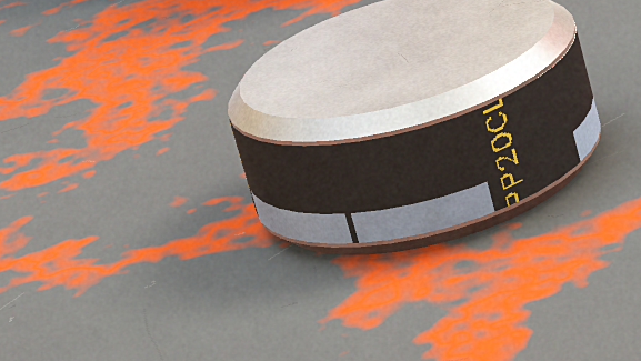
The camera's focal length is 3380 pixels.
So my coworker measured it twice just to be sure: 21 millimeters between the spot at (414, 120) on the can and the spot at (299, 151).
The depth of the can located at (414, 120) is 552 millimeters.
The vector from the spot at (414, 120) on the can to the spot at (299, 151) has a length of 21 millimeters.
